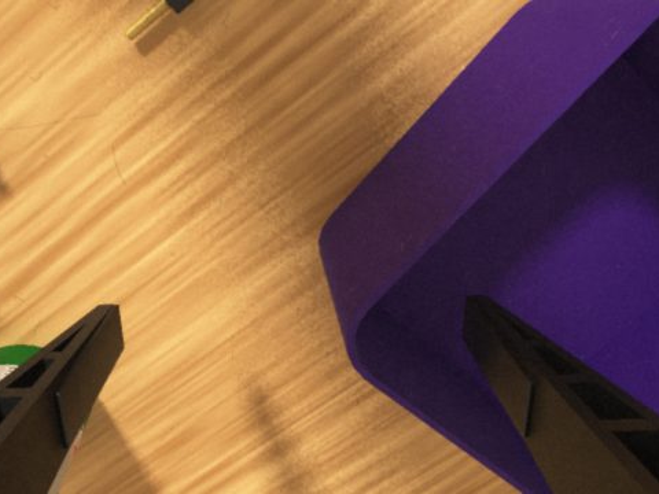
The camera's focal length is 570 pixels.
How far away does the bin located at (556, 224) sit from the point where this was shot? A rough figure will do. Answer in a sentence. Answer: The camera sees the bin located at (556, 224) at a depth of 23 cm.
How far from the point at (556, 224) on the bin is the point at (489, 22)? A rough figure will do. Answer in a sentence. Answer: A straight line from the point at (556, 224) on the bin to the point at (489, 22) would be 8 cm long.
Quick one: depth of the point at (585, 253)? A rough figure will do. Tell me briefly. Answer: The point at (585, 253) sits 24 cm from the camera.
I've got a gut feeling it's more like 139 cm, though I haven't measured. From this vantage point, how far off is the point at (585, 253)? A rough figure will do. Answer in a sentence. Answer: The camera is separated from the point at (585, 253) by 24 cm.
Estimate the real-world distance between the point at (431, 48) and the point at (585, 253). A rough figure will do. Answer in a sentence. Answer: Going straight from the point at (431, 48) to the point at (585, 253) covers 11 cm.
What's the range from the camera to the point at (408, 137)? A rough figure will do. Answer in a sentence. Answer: The camera sees the point at (408, 137) at a depth of 21 cm.
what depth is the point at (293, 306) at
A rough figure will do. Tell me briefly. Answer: The point at (293, 306) is at a depth of 24 cm.
